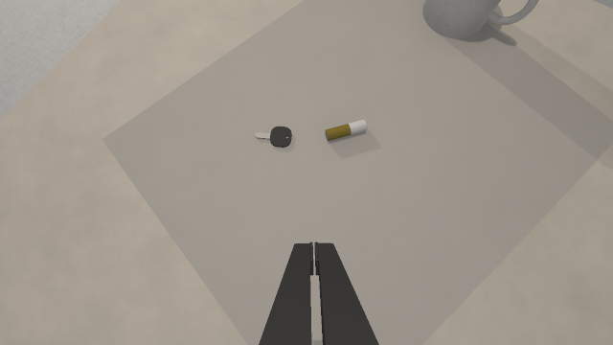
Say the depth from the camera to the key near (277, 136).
381 millimetres

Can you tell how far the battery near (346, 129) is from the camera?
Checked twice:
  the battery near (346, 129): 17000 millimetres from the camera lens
That 17000 millimetres doesn't fit this picture. I'd estimate 371 millimetres.

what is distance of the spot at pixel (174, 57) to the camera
421 millimetres

